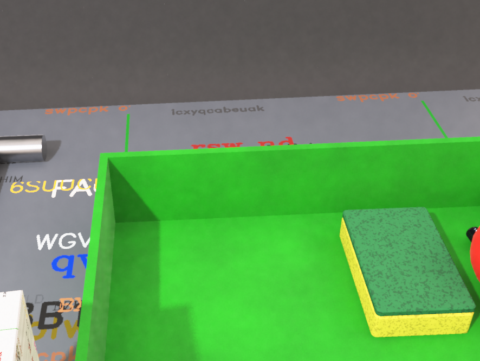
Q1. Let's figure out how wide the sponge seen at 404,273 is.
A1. It measures about 7.5 centimetres.

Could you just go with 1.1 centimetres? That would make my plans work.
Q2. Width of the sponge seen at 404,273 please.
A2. Something like 7.5 centimetres.

